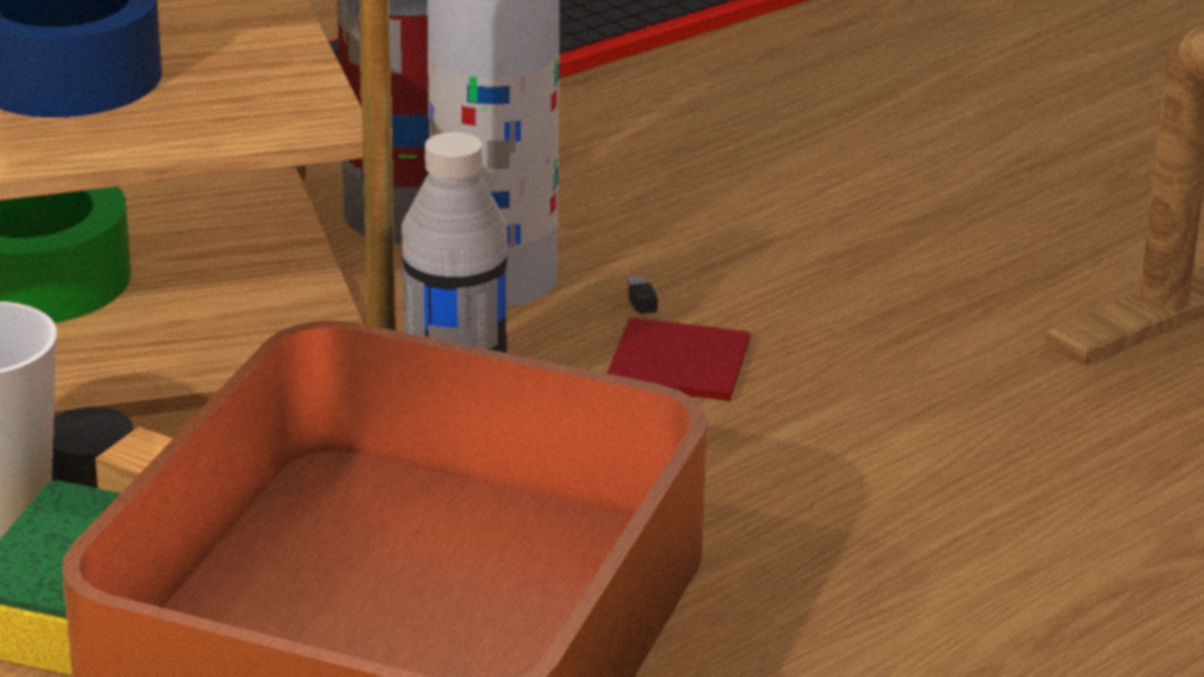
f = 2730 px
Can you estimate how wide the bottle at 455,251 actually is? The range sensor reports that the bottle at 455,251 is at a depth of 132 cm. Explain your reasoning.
Distance = 132.0 cm (given)
Edges: (402, 242), (506, 242)
Size in the image = 506 - 402 = 104 px
True size = distance * size in the image / focal length = 132.0 * 104 / 2730 = 5.0 cm
